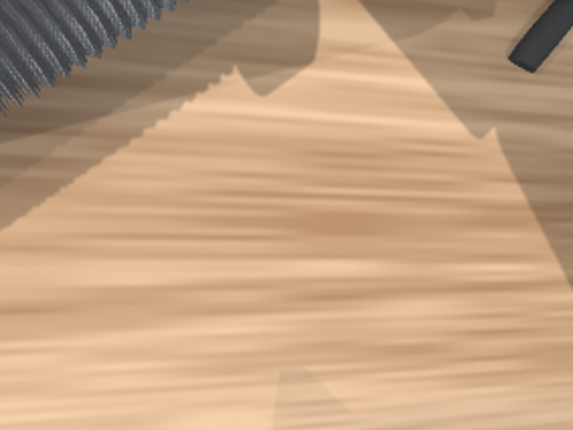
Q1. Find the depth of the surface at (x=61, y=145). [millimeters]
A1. 200 mm

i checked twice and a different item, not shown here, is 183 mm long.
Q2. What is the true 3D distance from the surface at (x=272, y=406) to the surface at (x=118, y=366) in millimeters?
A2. 37 mm

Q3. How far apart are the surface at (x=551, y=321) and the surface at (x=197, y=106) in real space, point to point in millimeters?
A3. 110 mm

